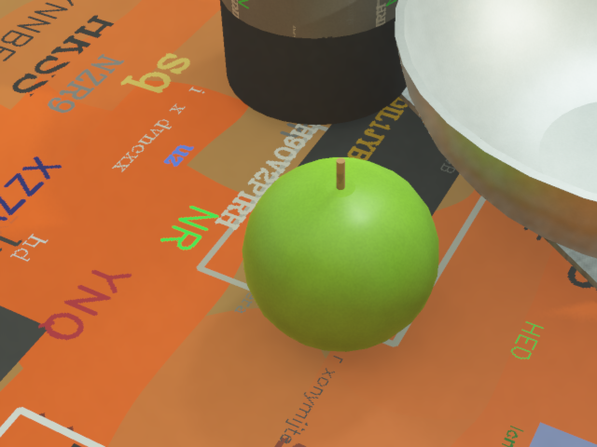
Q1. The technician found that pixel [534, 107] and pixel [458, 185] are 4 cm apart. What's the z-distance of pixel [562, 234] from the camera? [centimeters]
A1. 27 cm.

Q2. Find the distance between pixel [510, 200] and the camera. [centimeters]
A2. 27 cm.

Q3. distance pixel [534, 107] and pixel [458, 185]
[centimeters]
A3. 4 cm.

